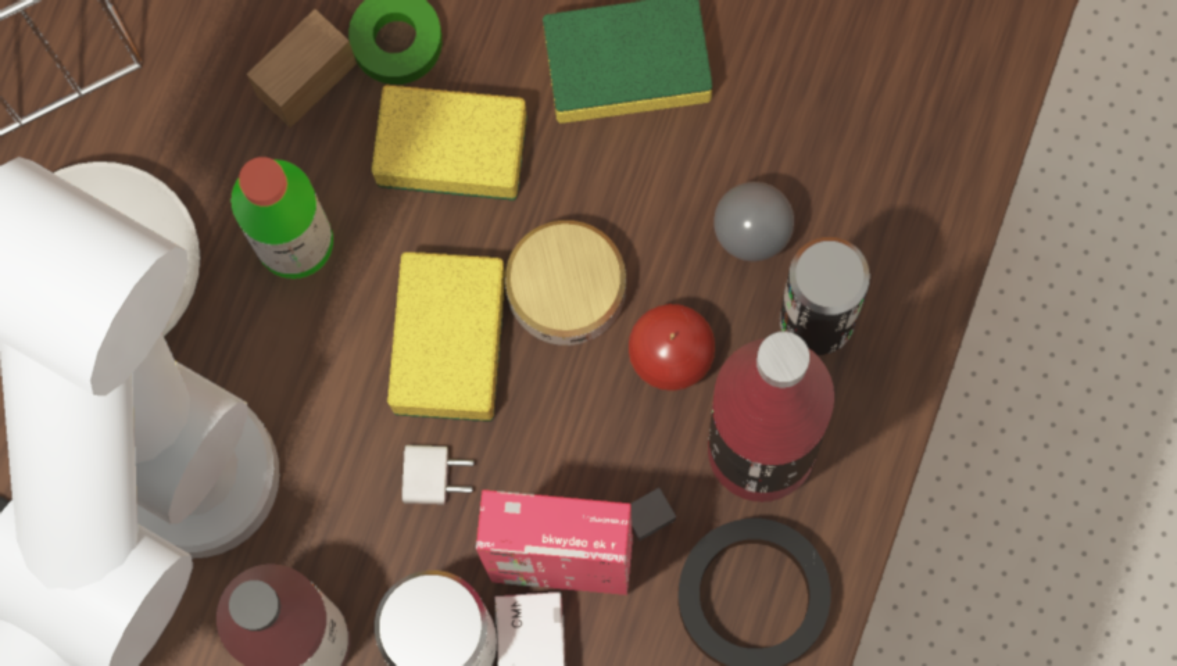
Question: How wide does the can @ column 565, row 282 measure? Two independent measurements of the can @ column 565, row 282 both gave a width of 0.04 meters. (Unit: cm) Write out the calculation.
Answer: Real size ≈ 4.0 cm (your figure)
So the width is 4.0 cm.
